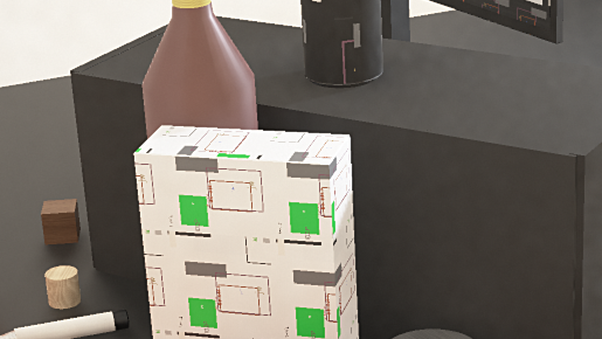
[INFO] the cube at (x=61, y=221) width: 0.03 m
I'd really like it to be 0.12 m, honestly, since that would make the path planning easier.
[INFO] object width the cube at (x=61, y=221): 0.03 m
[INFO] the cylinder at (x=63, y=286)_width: 0.03 m
